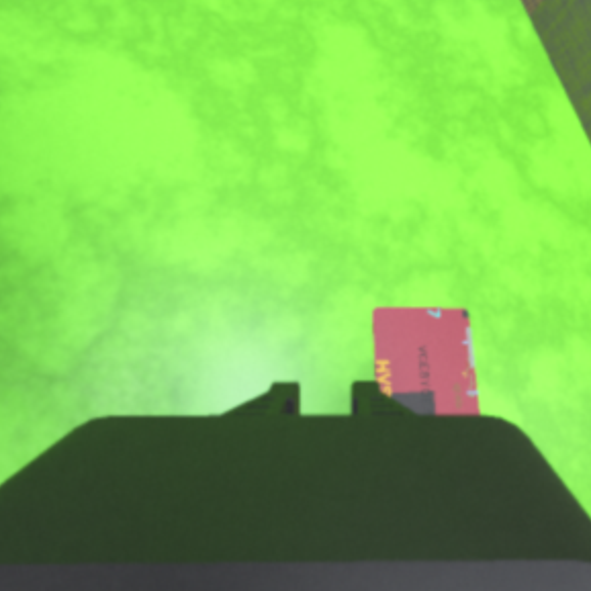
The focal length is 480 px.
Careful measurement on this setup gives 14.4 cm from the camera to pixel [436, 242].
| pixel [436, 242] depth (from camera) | 14.4 cm |
